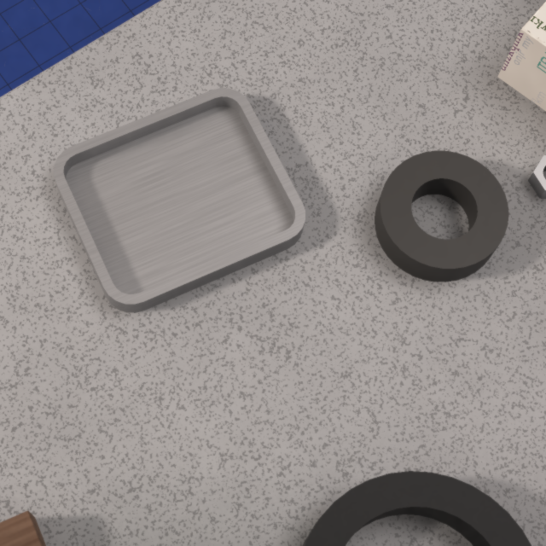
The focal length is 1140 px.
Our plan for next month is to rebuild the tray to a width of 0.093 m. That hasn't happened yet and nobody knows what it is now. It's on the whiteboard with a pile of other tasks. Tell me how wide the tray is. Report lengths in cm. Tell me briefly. Close to 10.6 centimetres.
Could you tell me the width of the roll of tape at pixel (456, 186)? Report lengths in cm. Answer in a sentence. That'd be about 6.1 centimetres.
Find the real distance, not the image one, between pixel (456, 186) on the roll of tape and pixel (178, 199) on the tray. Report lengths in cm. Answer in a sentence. It's about 13.7 centimetres.
